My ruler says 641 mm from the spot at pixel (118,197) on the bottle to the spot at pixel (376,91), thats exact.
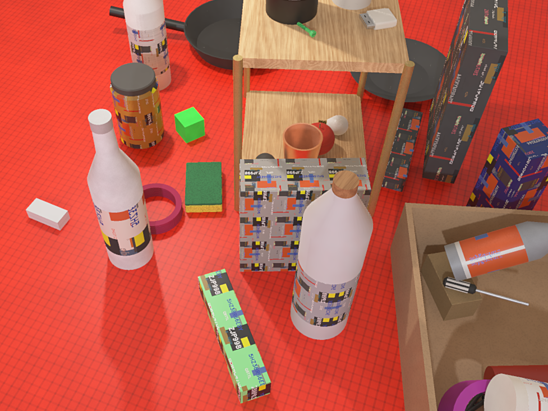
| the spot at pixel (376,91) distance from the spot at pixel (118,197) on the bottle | 641 mm |
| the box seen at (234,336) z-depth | 882 mm |
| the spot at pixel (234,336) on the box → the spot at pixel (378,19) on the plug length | 497 mm |
